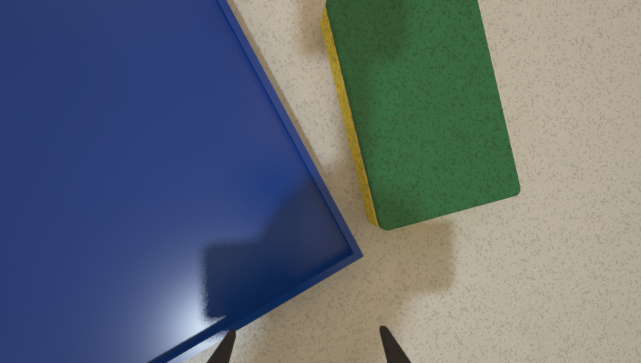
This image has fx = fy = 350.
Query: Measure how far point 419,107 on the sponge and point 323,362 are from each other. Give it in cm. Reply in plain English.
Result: A straight line from point 419,107 on the sponge to point 323,362 would be 13.6 centimetres long.
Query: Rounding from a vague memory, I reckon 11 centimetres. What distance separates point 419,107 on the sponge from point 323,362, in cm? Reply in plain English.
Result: The direct distance between point 419,107 on the sponge and point 323,362 works out to 13.6 centimetres.
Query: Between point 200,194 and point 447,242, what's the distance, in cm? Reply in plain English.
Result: As the crow flies, point 200,194 to point 447,242 is 13.1 centimetres.
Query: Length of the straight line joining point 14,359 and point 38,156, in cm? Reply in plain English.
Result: The distance from point 14,359 to point 38,156 is 9.3 centimetres.
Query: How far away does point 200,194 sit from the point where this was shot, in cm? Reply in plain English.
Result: Relative to the camera, point 200,194 sits at a depth of 17 centimetres.
